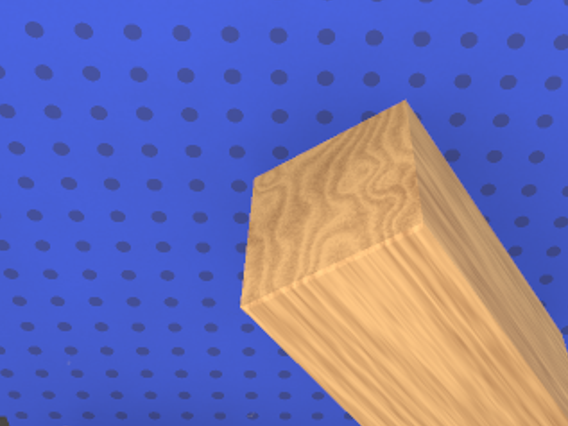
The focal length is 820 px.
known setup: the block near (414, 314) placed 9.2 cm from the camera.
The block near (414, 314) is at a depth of 9.2 cm.
